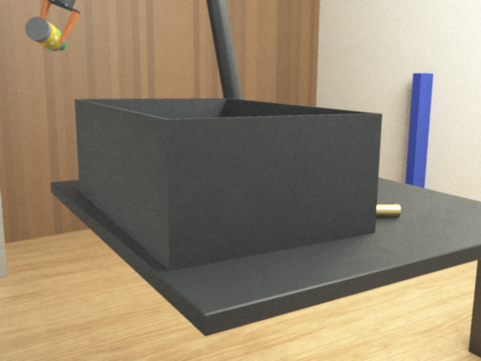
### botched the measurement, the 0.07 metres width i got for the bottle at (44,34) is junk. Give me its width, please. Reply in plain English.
The bottle at (44,34) measures 0.05 metres across.

